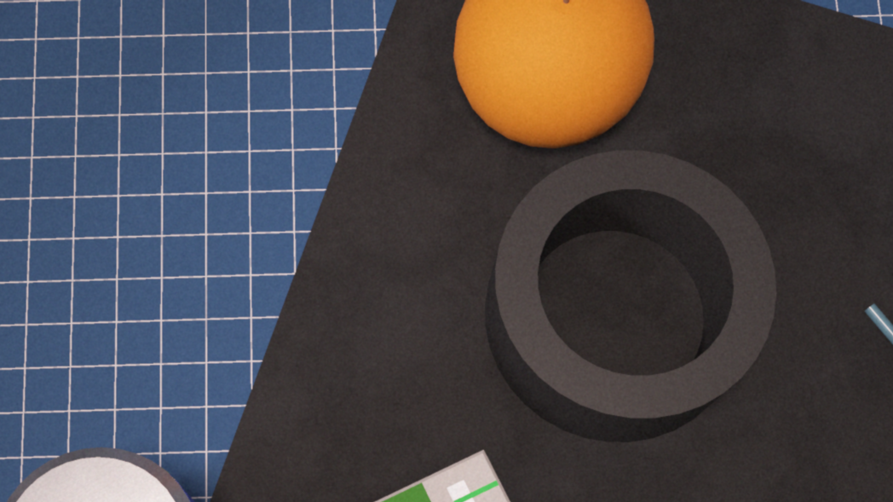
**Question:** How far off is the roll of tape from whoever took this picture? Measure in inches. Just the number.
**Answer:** 21.4

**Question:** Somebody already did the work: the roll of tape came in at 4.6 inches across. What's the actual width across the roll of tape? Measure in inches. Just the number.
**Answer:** 4.6

